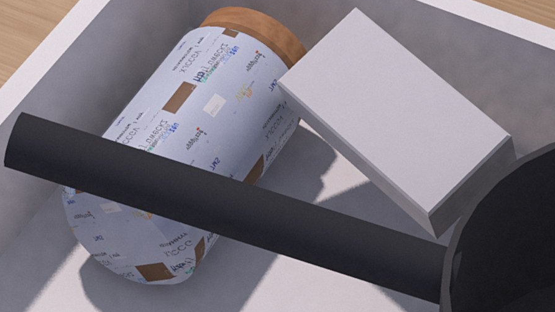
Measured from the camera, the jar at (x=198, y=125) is 0.686 m away.
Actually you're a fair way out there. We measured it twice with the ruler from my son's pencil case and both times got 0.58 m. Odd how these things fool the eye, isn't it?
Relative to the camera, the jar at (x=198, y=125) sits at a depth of 0.58 m.
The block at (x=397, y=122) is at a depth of 0.572 m.
